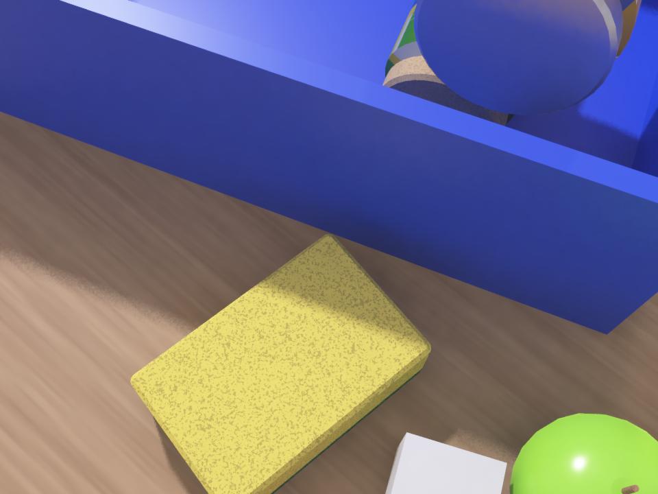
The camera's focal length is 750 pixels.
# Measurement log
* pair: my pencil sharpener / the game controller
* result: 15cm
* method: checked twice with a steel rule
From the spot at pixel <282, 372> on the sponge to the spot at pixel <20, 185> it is 18cm.
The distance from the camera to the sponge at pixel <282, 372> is 31cm.
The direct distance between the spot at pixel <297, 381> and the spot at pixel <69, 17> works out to 17cm.
